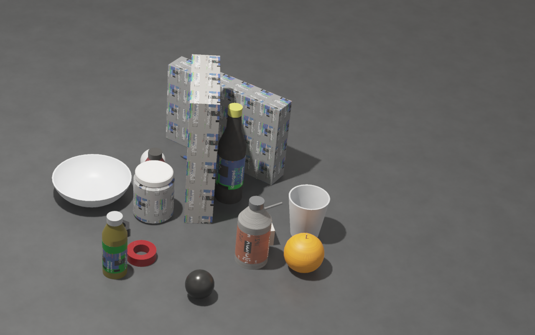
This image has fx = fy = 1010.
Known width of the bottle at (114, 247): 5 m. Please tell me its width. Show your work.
5 m can't be right, so I'll go by the picture.
Distance: about 192.9 cm
Edges: (102, 245), (127, 245)
Size in pixels = 127 - 102 = 25 px
Real size = distance * size in pixels / focal length = 192.9 * 25 / 1010 = 4.8 cm
